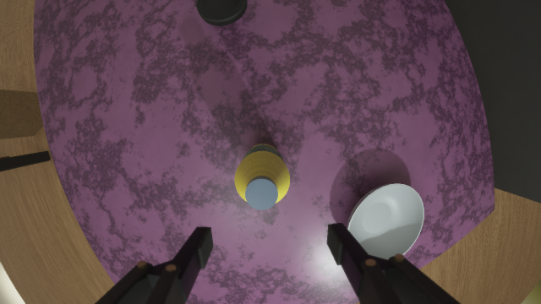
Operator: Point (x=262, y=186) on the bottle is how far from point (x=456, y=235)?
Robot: 21.9 inches
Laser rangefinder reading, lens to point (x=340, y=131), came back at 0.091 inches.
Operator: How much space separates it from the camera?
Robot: Roughly 14.9 inches. The 0.091 inches figure must have the wrong number or unit.
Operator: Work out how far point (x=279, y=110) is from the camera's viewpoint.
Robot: 14.7 inches
